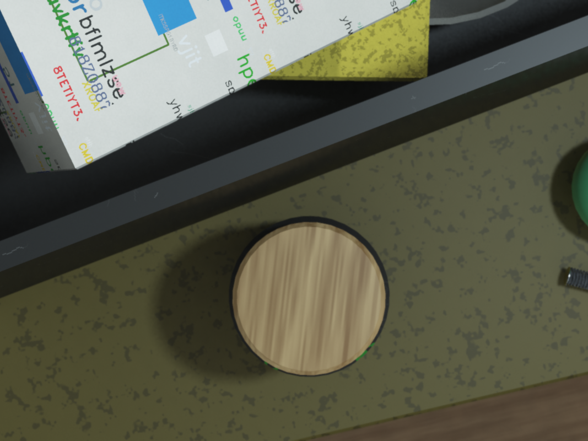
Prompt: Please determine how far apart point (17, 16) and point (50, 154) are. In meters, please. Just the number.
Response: 0.053

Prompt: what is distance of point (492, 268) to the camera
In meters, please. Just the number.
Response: 0.646

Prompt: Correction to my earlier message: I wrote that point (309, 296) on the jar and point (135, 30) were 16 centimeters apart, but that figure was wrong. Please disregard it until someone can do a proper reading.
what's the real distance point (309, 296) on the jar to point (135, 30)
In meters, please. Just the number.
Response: 0.147

